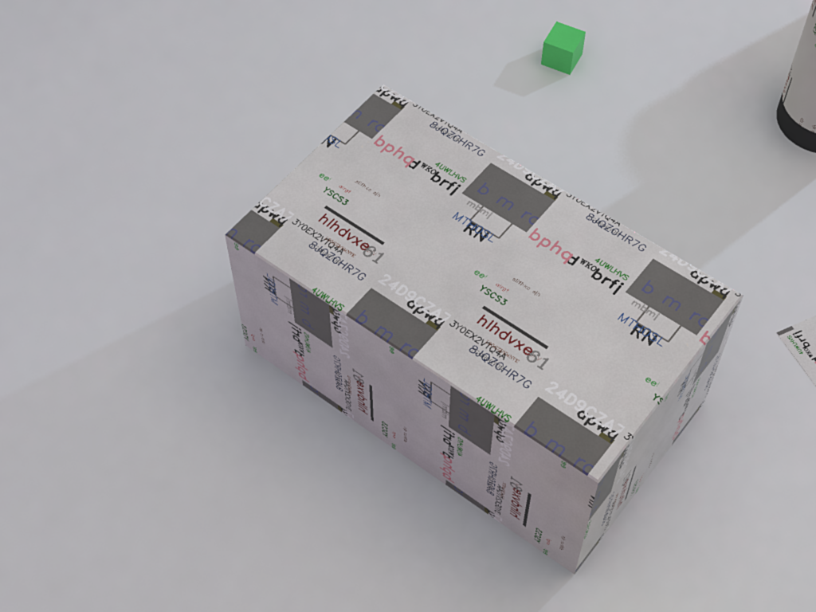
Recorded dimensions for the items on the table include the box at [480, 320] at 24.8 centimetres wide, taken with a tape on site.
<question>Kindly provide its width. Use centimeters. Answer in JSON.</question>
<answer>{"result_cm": 24.8}</answer>
